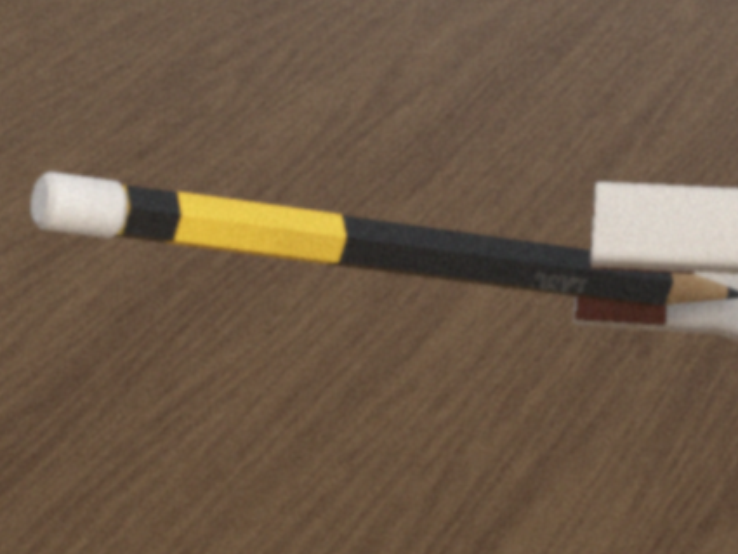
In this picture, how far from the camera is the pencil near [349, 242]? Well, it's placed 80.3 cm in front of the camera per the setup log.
80.3 cm.
